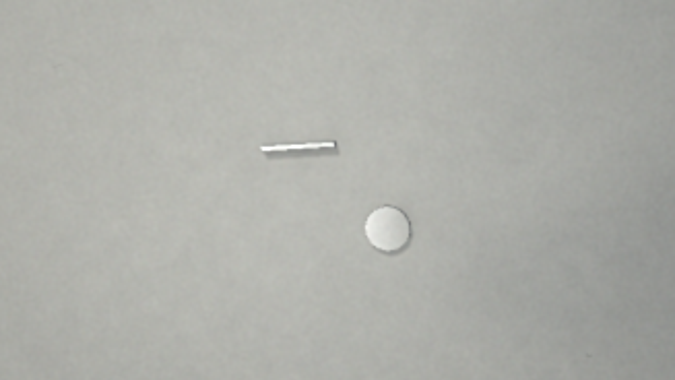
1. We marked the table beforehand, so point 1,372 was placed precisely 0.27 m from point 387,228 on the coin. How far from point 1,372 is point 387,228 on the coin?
0.27 m
